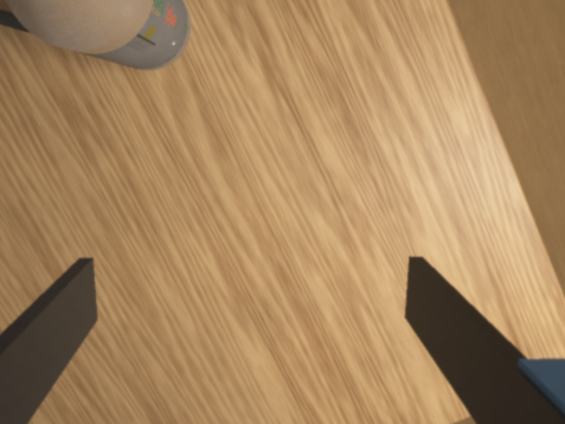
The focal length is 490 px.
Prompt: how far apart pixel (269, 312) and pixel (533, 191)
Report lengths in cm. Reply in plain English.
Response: Just about 107.8cm.

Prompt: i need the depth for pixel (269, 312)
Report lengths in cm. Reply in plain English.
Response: I'd estimate 41.4cm.

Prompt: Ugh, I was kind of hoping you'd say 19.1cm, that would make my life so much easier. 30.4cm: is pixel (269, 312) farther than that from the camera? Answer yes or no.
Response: Yes.

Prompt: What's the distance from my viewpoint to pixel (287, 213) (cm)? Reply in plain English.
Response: Approximately 39.7cm.

